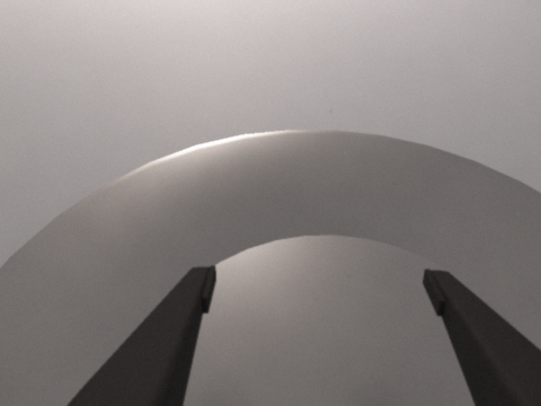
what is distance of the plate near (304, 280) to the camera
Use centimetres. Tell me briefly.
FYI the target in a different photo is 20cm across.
The plate near (304, 280) is at a depth of 19.1 centimetres.
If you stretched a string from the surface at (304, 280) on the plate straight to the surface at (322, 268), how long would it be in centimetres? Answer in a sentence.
Between the surface at (304, 280) on the plate and the surface at (322, 268), the distance is 0.9 centimetres.
